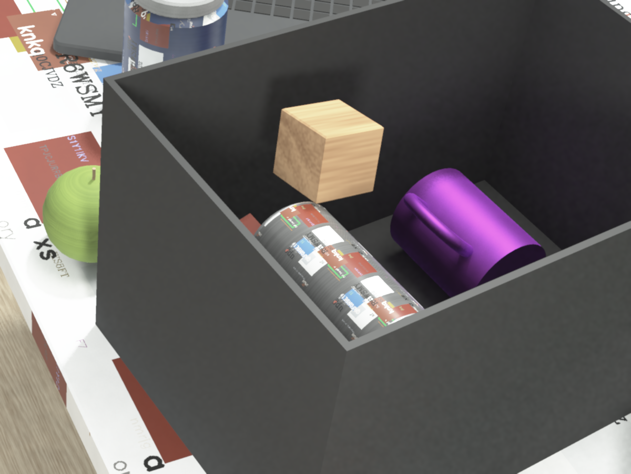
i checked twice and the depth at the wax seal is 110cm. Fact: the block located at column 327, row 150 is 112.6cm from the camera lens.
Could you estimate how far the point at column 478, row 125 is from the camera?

148cm.

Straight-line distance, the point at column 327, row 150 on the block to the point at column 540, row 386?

27.5cm

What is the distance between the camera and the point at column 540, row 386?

It's 114.9cm away.

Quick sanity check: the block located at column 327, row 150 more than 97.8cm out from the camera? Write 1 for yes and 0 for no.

1

